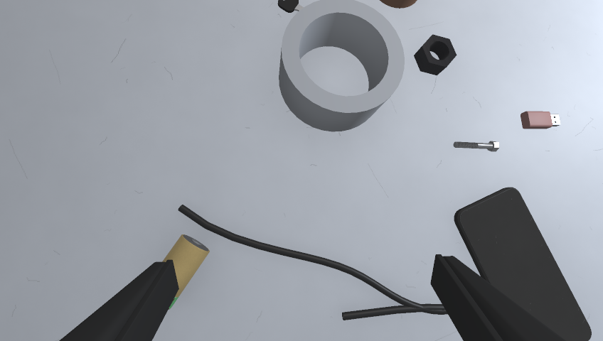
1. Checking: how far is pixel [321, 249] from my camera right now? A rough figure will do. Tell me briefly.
Roughly 26 centimeters from the viewpoint.
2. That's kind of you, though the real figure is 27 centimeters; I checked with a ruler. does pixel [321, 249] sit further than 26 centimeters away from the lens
Yes
